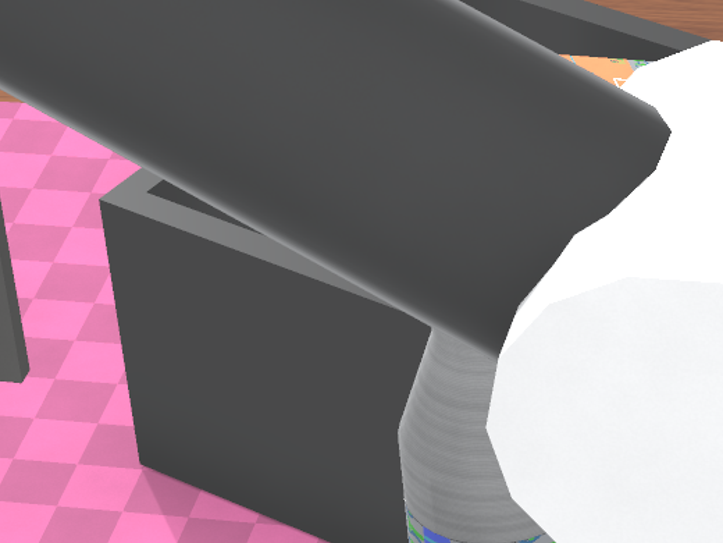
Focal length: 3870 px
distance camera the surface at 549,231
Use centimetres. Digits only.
90
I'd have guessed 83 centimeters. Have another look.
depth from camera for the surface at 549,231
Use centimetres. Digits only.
90
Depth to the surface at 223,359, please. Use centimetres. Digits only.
140
